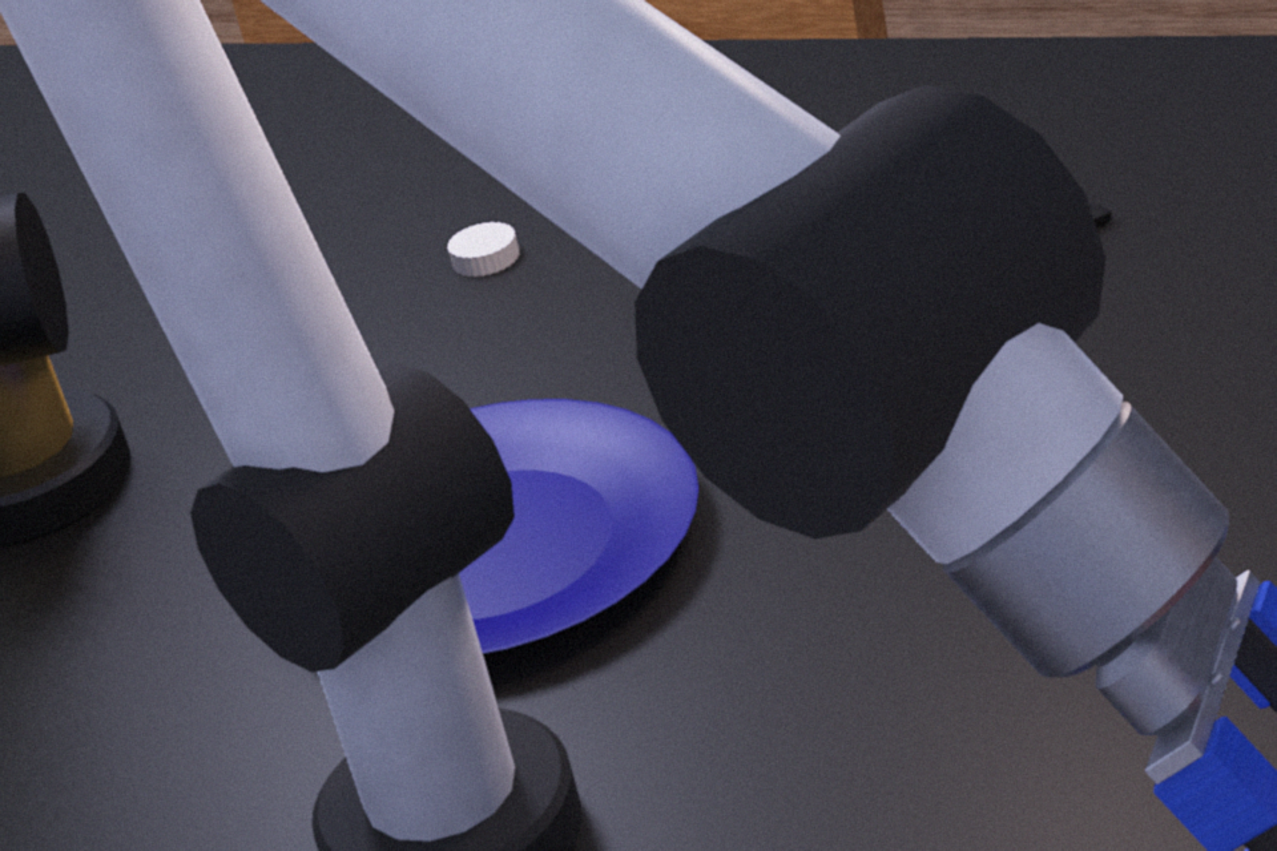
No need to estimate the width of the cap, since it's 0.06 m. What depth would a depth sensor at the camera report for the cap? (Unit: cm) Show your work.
Actual size = 6.0 cm (as stated)
Opposite edges: (451, 257), (516, 241)
Size in the image = √((516 - 451)² + (257 - 241)²) = 67 px
Focal length ≈ 2410 px
Distance from the camera = focal length × actual size / size in the image = 2410 × 6.0 / 67 = 215.8 cm
